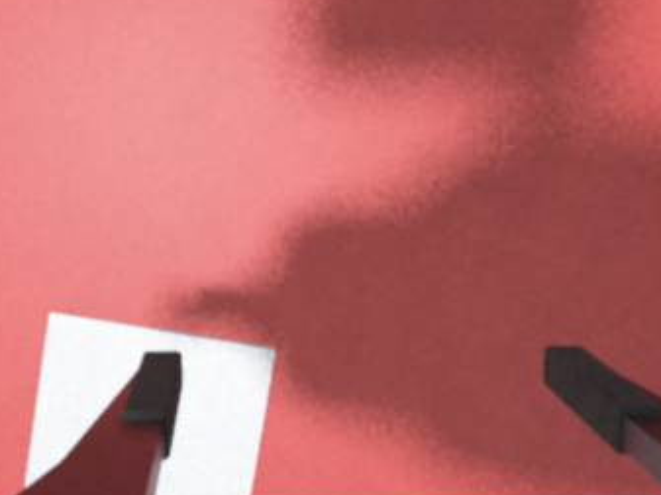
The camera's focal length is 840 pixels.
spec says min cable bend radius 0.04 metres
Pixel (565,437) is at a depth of 0.23 metres.
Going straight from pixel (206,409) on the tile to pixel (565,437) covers 0.09 metres.
